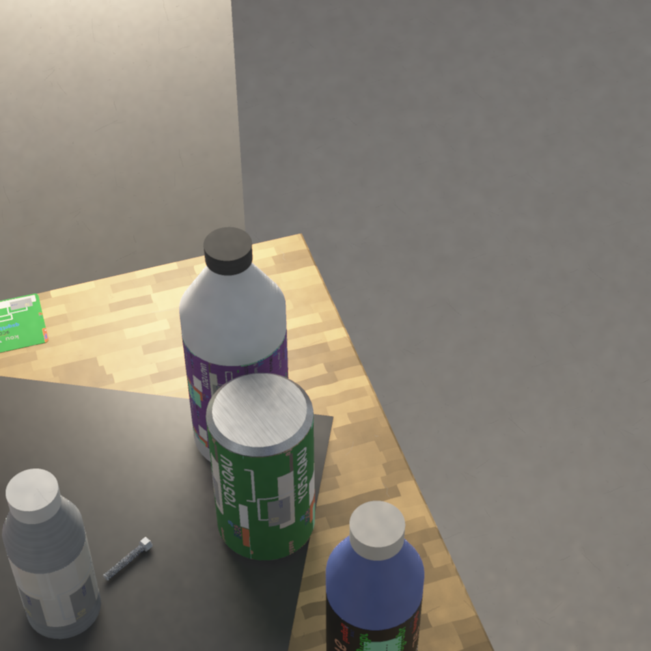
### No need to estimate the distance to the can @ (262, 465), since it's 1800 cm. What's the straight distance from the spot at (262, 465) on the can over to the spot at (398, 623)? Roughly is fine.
13 cm.

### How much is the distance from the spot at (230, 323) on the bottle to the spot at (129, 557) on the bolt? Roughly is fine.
17 cm.

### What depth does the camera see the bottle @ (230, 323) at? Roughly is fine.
85 cm.

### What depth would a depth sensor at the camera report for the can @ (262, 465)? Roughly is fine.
That 1800 cm doesn't fit this picture. I'd estimate 81 cm.

